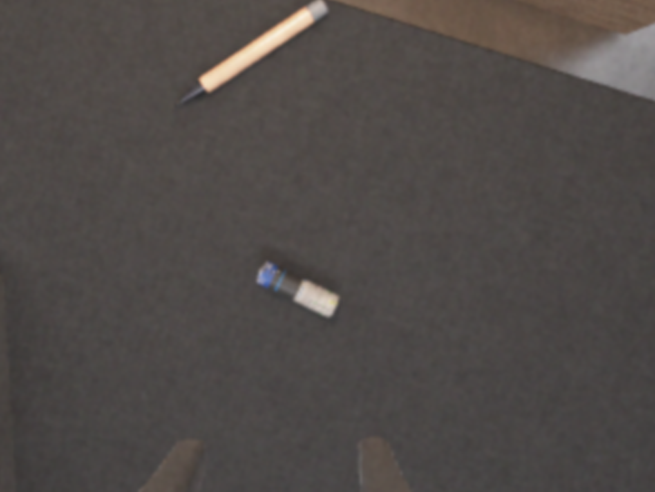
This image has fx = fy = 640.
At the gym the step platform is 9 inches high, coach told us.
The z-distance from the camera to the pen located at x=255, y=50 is 15 inches.
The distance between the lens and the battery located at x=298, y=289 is 15 inches.
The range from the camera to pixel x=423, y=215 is 16 inches.
